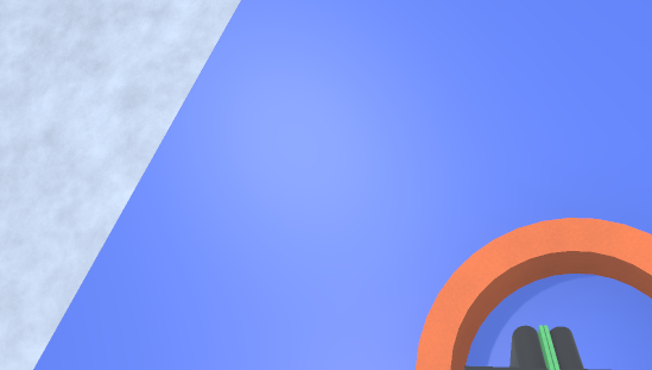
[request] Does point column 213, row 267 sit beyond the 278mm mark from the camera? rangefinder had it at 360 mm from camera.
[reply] yes
